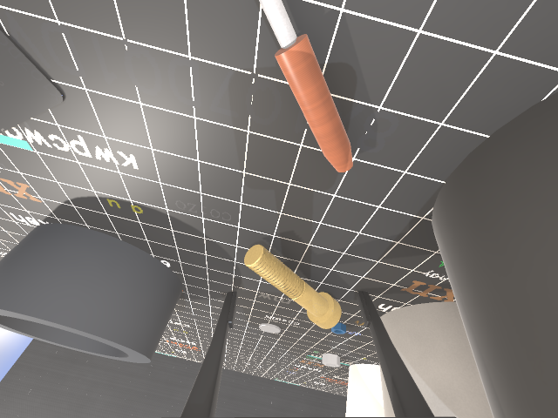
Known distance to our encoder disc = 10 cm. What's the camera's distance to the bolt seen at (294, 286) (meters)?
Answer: The depth is 0.125m.
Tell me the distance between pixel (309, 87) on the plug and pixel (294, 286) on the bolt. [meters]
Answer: Close to 0.096m.
